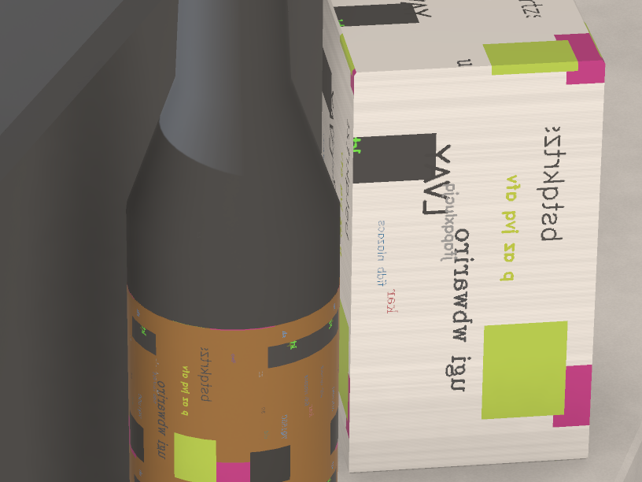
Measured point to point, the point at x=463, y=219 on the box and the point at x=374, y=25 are 7 cm apart.
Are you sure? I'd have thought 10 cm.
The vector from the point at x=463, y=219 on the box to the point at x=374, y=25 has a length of 7 cm.
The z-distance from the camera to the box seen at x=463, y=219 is 124 cm.
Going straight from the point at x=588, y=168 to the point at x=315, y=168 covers 15 cm.
